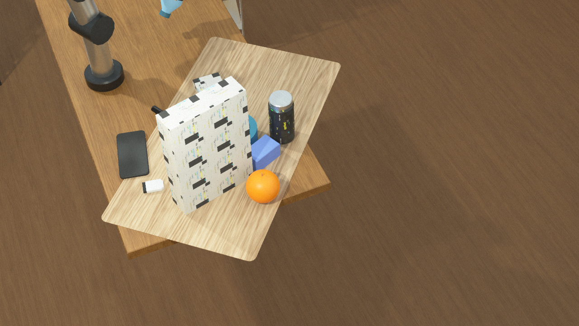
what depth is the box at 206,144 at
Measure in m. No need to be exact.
The box at 206,144 has a depth from the camera of 1.8 metres.
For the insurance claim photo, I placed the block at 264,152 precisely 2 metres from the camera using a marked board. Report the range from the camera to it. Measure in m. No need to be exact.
The block at 264,152 is at a depth of 2 metres.
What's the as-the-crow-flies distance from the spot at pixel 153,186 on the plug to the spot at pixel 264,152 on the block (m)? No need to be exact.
Measured in 3D, the distance from the spot at pixel 153,186 on the plug to the spot at pixel 264,152 on the block is 0.3 metres.
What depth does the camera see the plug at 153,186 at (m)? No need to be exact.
The z-distance from the camera to the plug at 153,186 is 2 metres.
